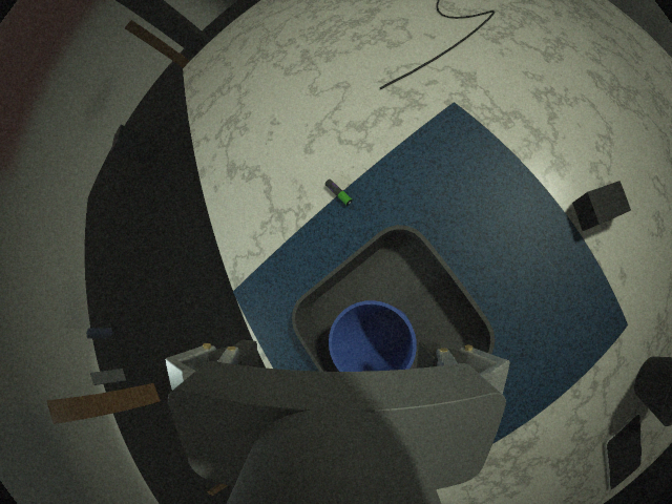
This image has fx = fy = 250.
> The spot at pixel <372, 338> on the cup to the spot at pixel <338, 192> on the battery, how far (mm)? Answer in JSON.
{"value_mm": 180}
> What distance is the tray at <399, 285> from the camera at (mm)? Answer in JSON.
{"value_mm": 275}
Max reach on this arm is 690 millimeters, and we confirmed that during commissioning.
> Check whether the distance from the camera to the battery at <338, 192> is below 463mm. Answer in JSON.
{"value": true}
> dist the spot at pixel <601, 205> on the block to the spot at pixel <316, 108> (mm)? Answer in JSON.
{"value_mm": 411}
